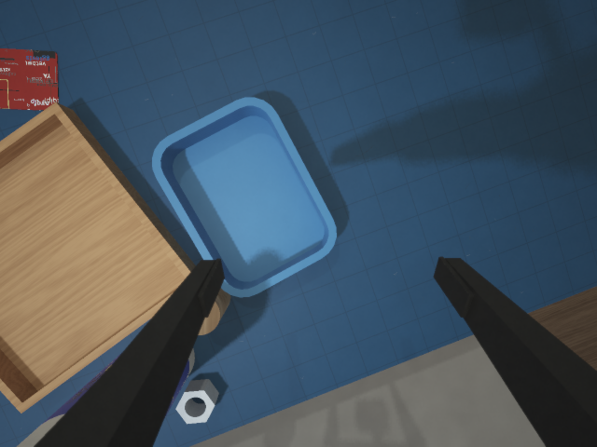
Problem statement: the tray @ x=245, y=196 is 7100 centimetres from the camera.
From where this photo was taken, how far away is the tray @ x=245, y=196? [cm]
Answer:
Roughly 25 centimetres. The 7100 centimetres figure must have the wrong number or unit.
